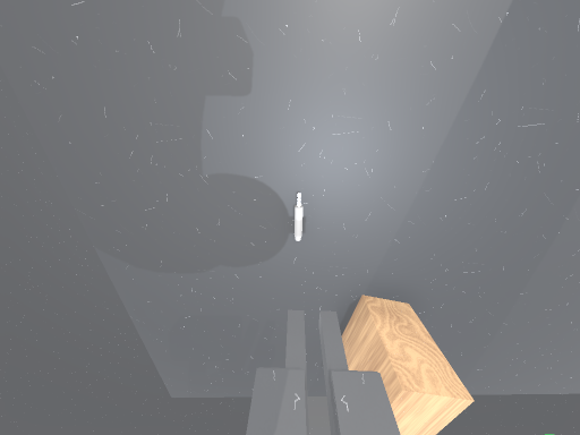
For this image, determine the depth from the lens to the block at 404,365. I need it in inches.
~7.1 inches
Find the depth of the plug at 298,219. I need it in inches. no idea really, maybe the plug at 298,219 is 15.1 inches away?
~7.9 inches
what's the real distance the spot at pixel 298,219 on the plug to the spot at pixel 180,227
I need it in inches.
~5.1 inches
